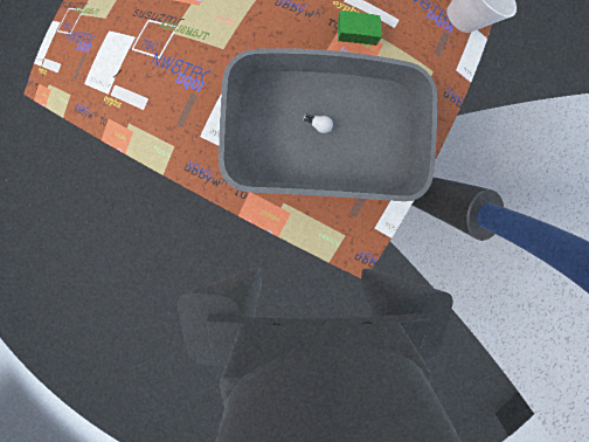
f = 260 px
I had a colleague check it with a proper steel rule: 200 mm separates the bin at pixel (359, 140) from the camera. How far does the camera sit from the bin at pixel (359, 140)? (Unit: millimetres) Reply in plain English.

In camera coordinates, the bin at pixel (359, 140) has a depth of 200 mm.

